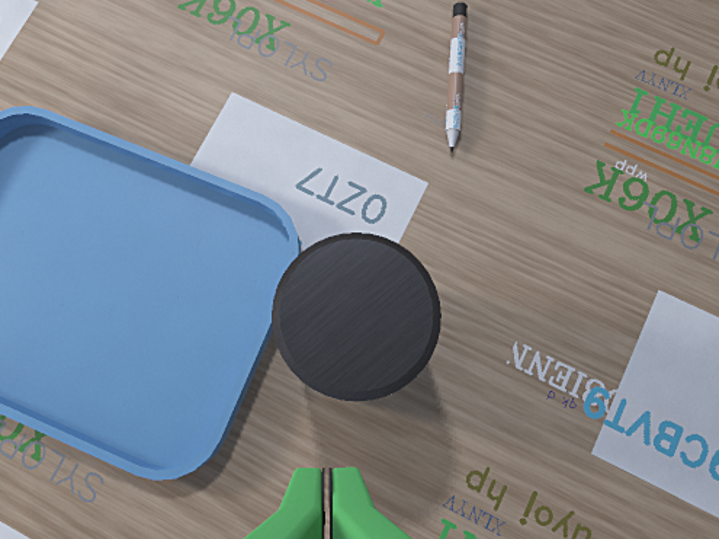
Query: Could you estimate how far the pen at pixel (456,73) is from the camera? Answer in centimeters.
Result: 39.9 cm
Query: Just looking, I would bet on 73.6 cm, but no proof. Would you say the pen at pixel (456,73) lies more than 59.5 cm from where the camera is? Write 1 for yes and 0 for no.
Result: 0
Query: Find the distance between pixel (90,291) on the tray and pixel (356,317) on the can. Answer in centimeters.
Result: 19.7 cm
